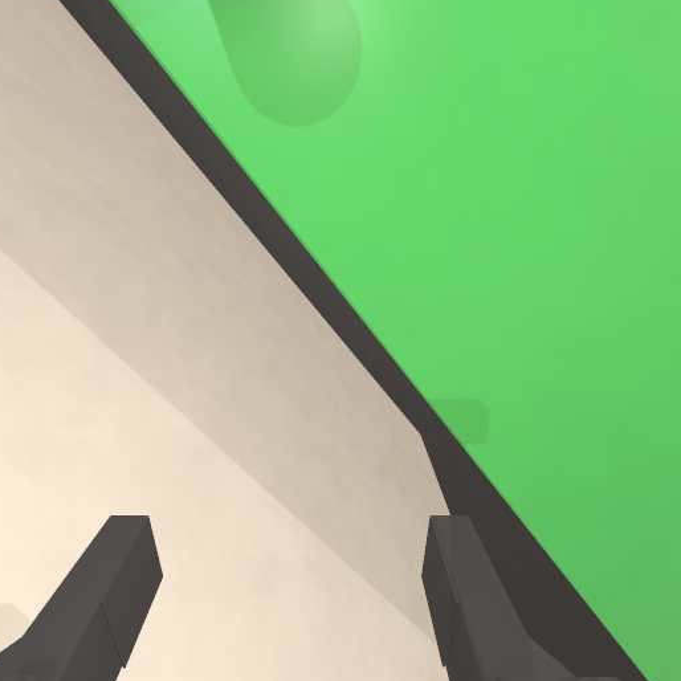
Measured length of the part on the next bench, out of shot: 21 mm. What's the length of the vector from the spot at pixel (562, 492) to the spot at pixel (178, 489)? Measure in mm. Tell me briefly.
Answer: Around 328 mm.
